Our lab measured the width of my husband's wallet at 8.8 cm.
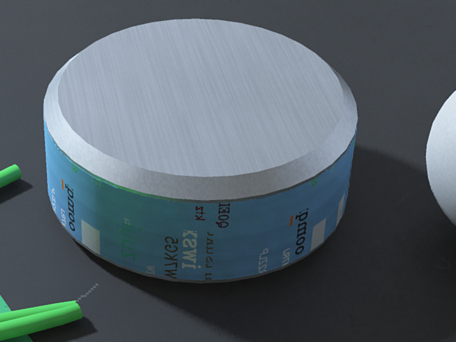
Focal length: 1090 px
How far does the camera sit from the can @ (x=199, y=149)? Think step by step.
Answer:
Real size ≈ 8.0 cm
Edge pixels: (46, 150), (353, 150)
Apparent size = 353 - 46 = 307 px
Depth = focal length × real size / apparent size = 1090 × 8.0 / 307 = 28.4 cm
